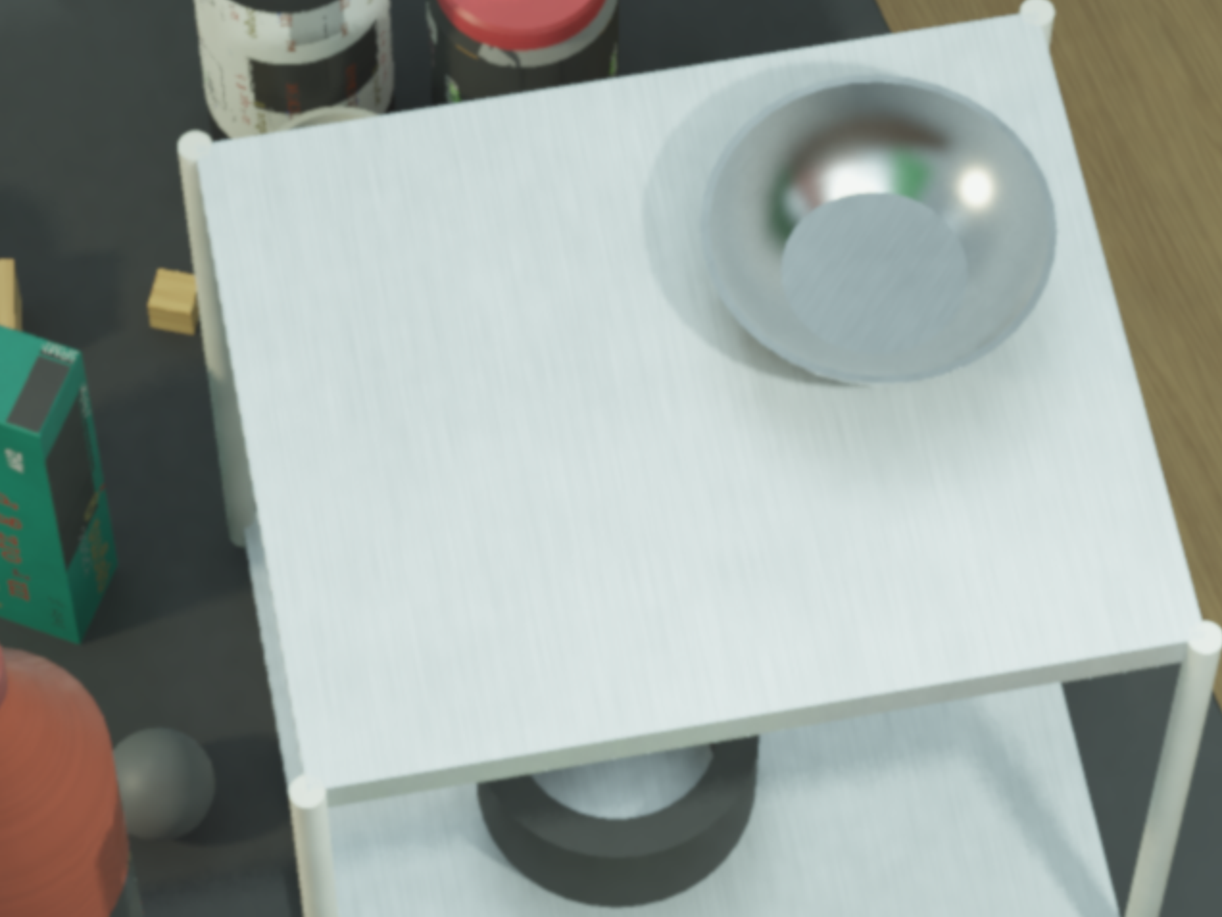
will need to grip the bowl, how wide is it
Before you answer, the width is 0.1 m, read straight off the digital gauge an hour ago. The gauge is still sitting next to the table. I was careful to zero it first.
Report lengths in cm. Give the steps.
Real span = 10.0 cm, as given
Answer: 10.0 cm
